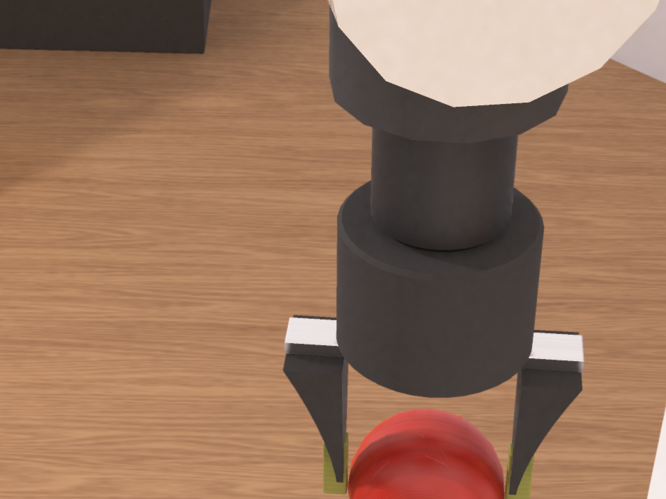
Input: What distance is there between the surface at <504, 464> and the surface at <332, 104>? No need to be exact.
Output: 1.1 m
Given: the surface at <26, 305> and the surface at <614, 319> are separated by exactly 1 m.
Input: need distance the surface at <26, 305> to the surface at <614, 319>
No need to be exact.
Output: 1 m
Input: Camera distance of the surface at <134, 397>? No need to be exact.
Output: 2.4 m
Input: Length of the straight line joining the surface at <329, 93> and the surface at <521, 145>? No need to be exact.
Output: 0.4 m
